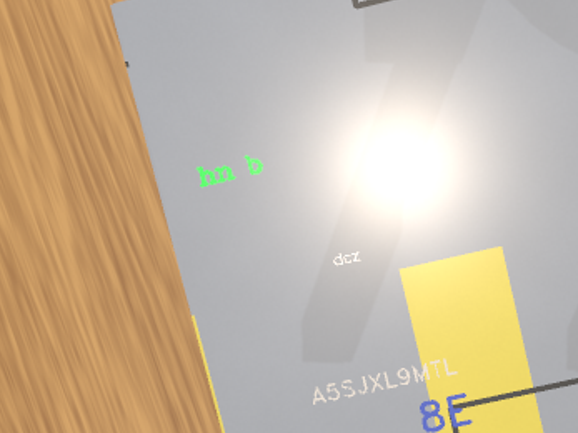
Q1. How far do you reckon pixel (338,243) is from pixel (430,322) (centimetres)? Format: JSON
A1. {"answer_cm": 2.7}

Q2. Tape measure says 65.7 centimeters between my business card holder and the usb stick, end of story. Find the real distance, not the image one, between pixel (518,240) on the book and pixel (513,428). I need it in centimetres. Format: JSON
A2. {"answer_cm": 4.3}

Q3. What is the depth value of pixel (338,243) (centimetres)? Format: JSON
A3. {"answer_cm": 16.1}

